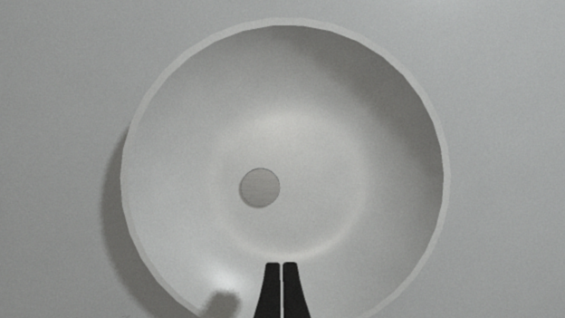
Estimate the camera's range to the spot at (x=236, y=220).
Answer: 6.6 in.
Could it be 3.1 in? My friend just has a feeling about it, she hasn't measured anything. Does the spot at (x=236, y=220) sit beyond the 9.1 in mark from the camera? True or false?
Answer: False.
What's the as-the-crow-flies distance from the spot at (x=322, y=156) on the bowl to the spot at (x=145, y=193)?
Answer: 3.3 in.
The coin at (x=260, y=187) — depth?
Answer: 6.4 in.
